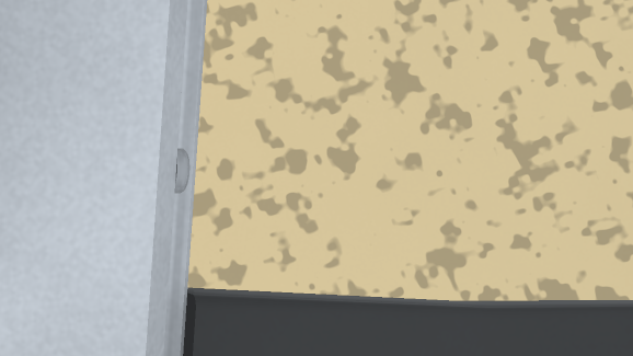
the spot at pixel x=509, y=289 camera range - 0.587 metres
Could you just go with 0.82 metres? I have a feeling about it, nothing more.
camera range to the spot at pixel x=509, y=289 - 0.587 metres
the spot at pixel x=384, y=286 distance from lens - 0.588 metres
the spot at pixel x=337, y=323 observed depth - 0.324 metres
